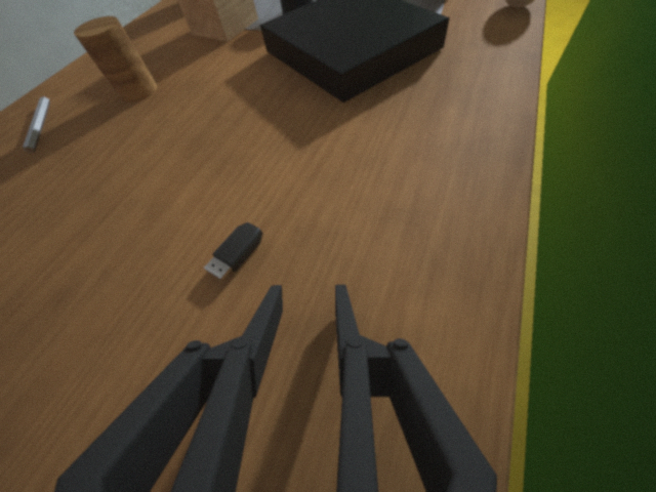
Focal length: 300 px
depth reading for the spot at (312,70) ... 27.2 cm
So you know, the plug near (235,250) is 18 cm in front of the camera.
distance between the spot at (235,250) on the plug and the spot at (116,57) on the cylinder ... 23.4 cm
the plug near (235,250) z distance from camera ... 18 cm
